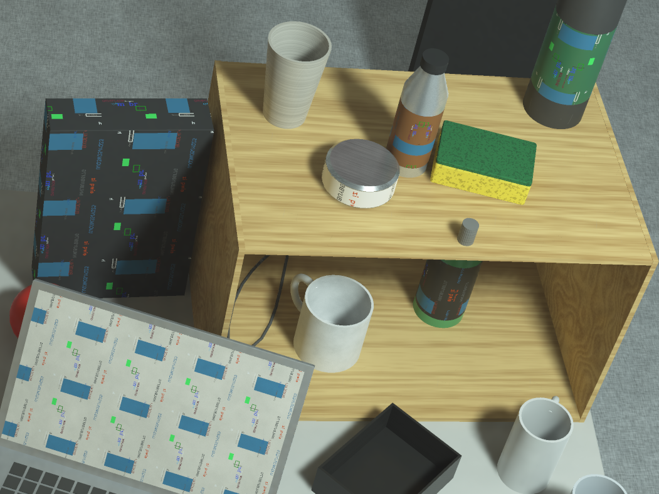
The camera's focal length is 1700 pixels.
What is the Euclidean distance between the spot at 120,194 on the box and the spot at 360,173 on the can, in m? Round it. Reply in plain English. Roughly 0.3 m.
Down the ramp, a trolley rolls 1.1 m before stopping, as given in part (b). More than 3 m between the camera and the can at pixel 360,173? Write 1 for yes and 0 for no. 0
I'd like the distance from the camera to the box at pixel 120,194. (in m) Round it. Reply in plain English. Roughly 2 m from the viewpoint.
